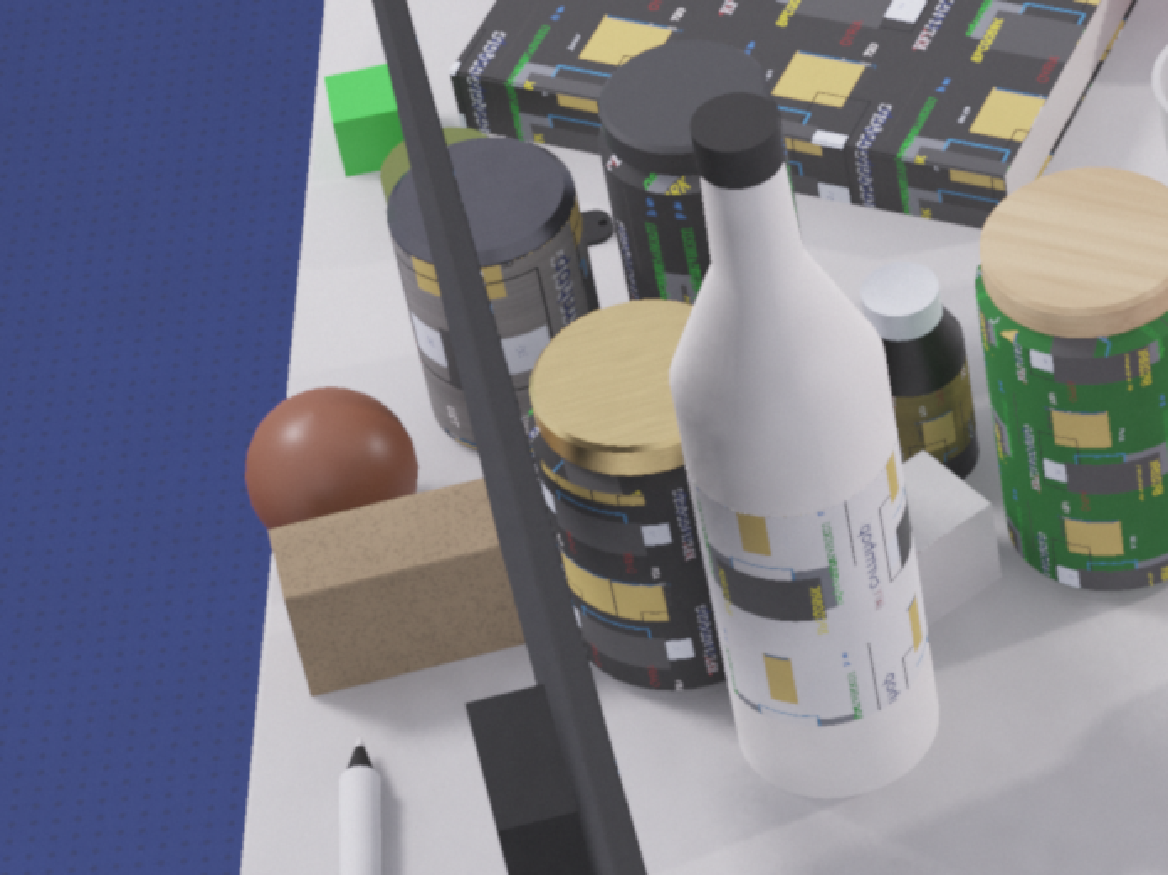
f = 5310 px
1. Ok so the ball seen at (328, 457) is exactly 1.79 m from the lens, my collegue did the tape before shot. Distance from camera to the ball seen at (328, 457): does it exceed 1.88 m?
nope
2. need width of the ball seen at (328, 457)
0.06 m
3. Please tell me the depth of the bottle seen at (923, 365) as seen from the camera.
1.79 m
